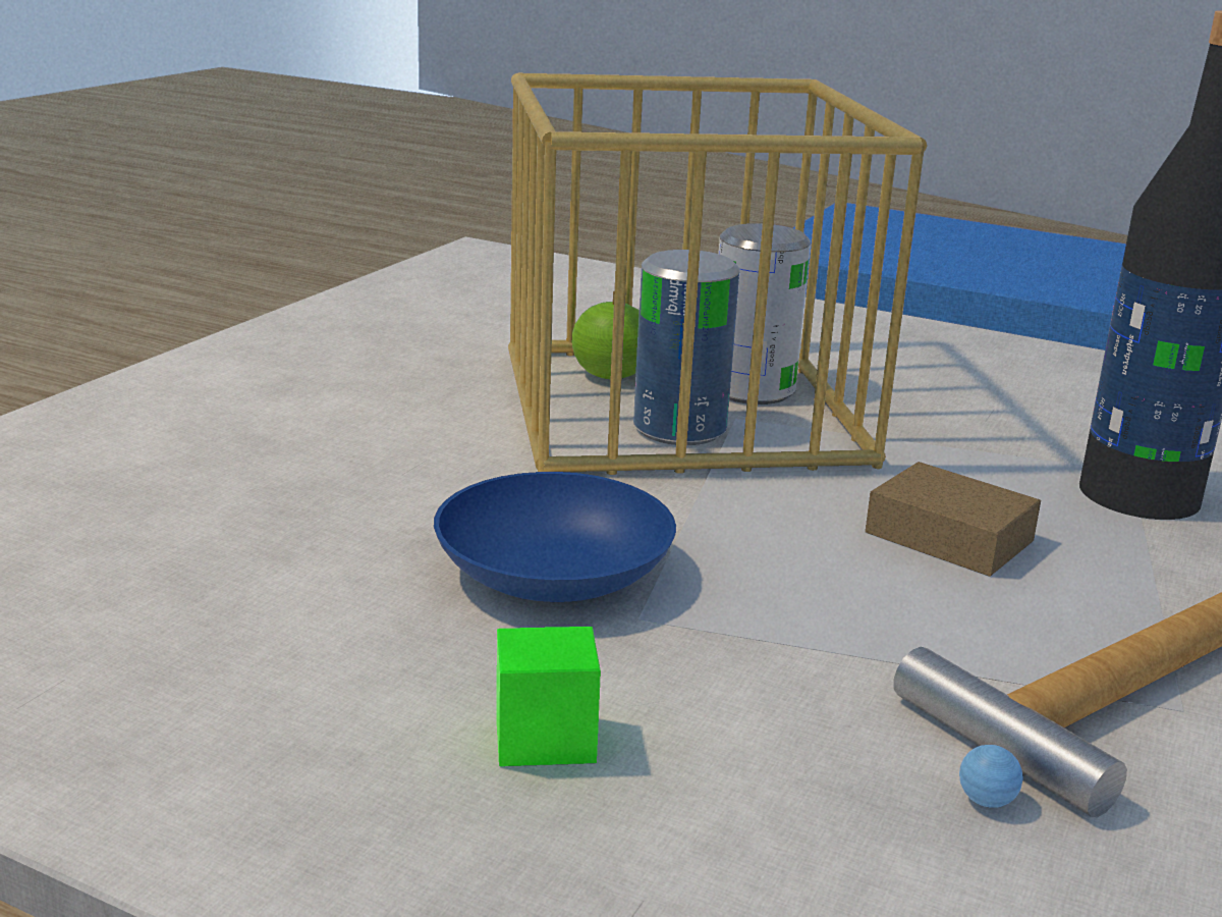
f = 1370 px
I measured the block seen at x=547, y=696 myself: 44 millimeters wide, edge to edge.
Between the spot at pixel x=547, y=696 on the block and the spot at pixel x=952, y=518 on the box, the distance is 304 millimeters.
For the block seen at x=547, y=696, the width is 44 millimeters.
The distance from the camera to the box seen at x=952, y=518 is 783 millimeters.
